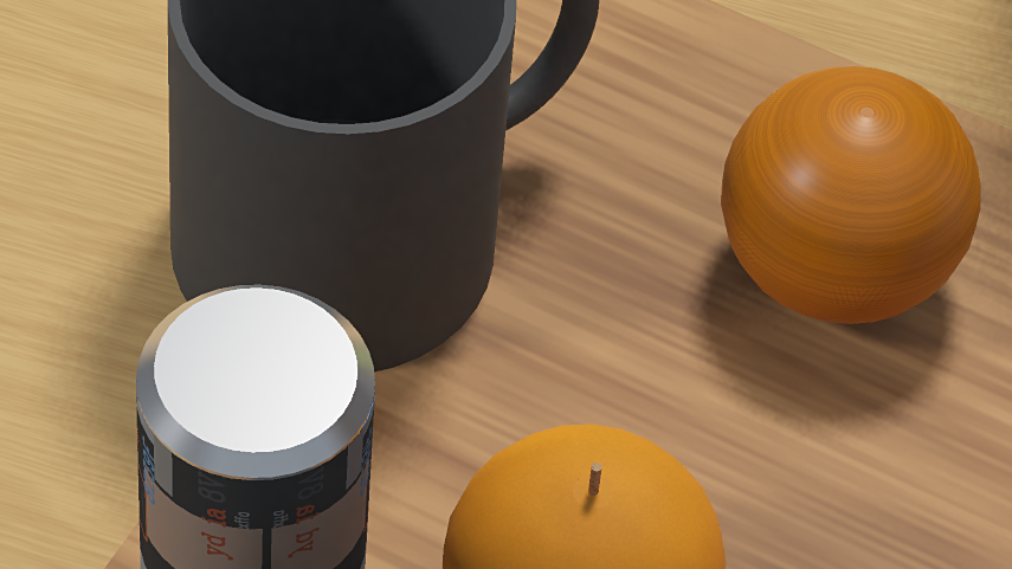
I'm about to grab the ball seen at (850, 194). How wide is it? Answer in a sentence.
The span of the ball seen at (850, 194) from edge to edge is 6.6 centimetres.
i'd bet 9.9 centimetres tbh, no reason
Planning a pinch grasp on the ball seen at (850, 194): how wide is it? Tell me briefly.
The width of the ball seen at (850, 194) is 6.6 centimetres.
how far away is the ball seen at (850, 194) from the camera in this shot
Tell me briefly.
The depth of the ball seen at (850, 194) is 104 centimetres.
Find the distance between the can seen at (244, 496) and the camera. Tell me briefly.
The can seen at (244, 496) sits 90.8 centimetres from the camera.
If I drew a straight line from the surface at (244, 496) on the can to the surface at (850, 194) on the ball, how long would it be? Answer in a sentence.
Between the surface at (244, 496) on the can and the surface at (850, 194) on the ball, the distance is 21.4 centimetres.
